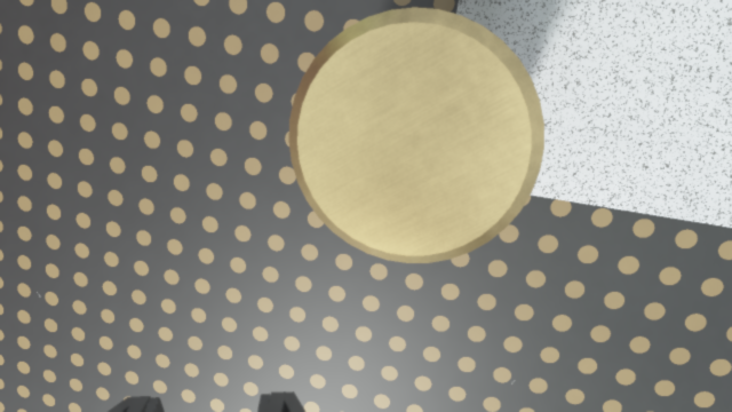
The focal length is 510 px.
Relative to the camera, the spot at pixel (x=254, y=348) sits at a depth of 306 mm.
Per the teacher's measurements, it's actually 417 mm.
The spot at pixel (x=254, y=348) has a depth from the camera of 417 mm.
